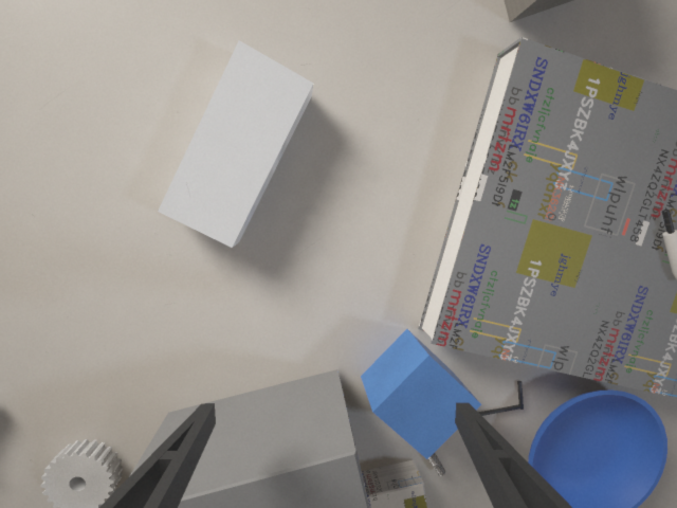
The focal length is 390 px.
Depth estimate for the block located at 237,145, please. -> approximately 19.8 cm
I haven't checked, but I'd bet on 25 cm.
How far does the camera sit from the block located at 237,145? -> approximately 19.8 cm
